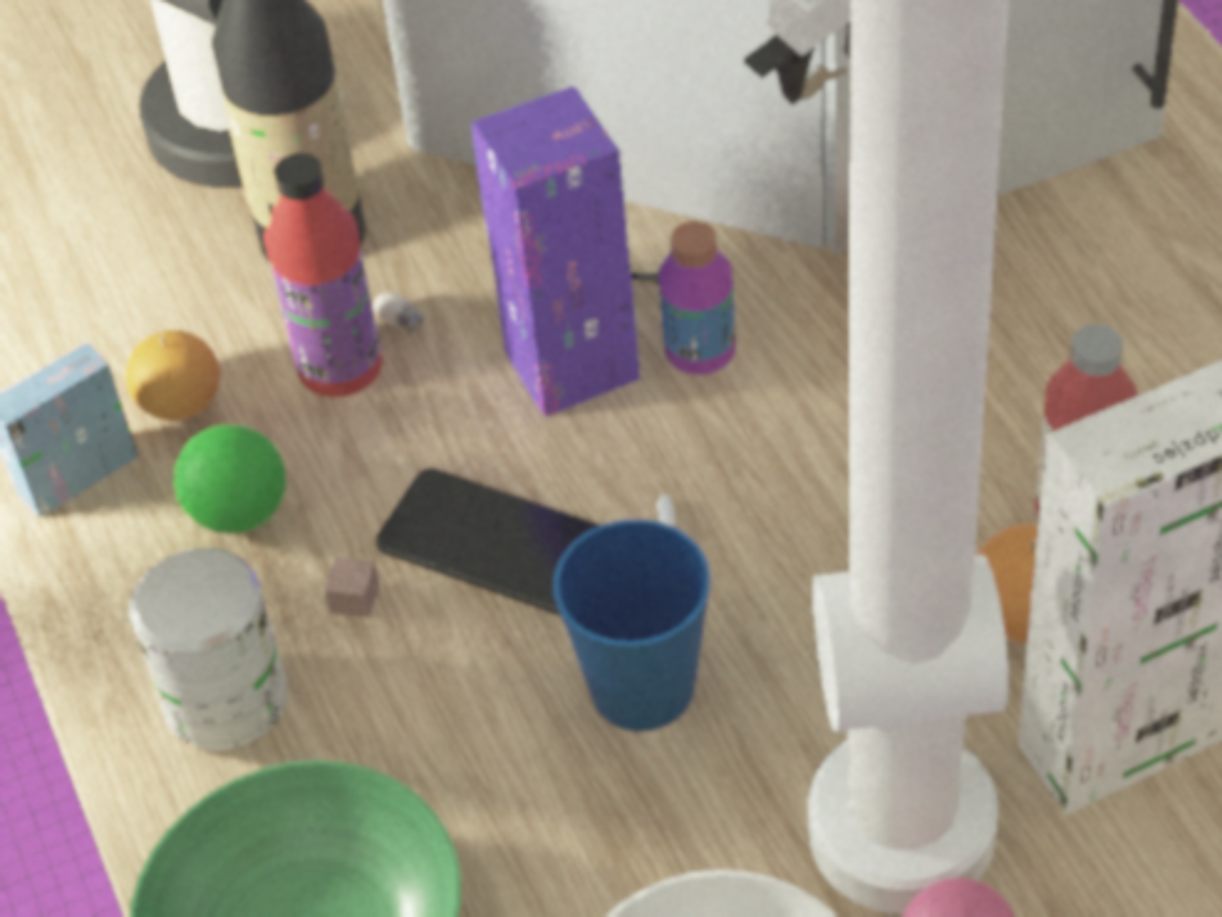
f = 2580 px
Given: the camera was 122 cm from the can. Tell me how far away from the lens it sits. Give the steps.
Distance ≈ 122.0 cm (as stated)
No estimate is needed, so the answer is 122.0 cm.
